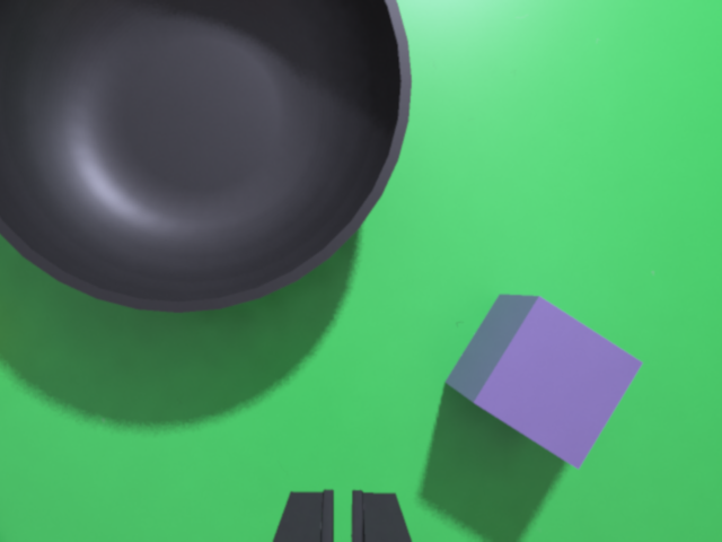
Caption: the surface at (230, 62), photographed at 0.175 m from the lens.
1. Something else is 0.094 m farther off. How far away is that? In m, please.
0.269 m
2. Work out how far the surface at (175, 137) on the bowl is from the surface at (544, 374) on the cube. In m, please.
~0.123 m
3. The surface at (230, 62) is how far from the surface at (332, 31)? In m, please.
~0.032 m
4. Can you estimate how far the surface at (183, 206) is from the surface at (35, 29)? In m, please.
~0.061 m
